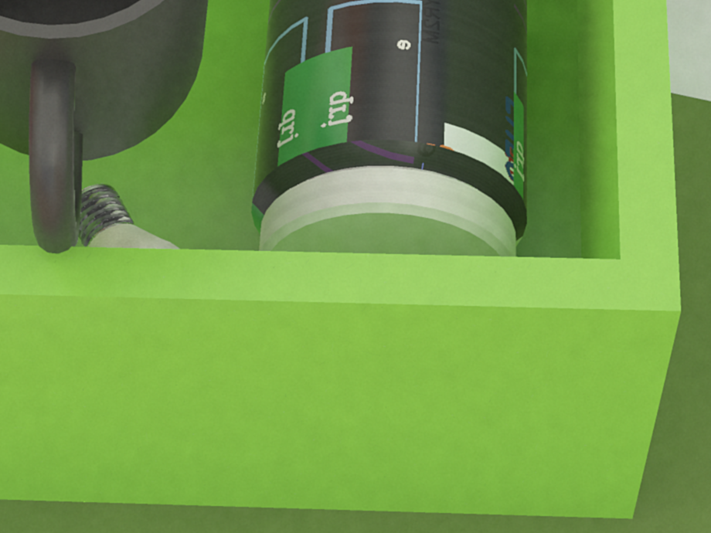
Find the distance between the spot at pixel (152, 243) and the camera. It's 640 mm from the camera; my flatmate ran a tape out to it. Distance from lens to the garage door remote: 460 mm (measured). 640 mm
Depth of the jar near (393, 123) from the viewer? 596 mm
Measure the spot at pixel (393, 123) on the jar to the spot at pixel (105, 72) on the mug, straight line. 117 mm
